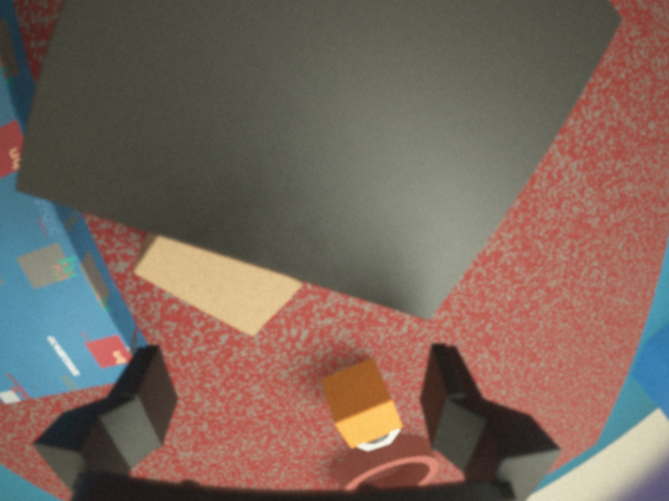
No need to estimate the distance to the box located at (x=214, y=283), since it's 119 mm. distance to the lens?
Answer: It's 119 mm, as stated.
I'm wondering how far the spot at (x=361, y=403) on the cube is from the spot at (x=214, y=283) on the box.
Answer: 88 mm
